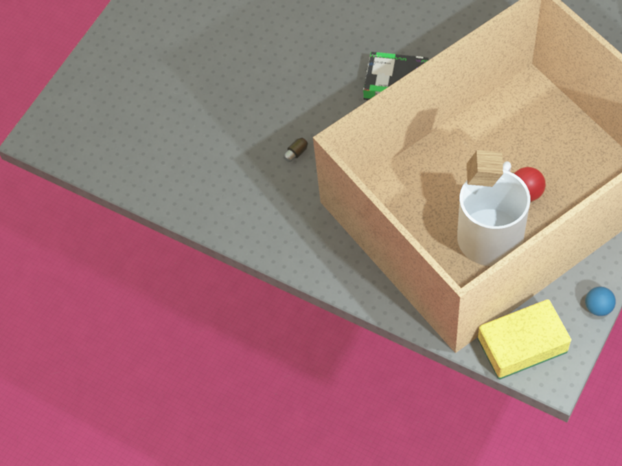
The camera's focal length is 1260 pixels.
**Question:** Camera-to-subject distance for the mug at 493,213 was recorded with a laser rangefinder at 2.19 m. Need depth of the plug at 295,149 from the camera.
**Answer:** approx. 2.26 m

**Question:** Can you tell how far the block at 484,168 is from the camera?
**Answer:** approx. 2.02 m

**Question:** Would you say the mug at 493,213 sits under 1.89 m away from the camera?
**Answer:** no

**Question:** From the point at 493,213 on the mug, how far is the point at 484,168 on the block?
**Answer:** approx. 0.18 m

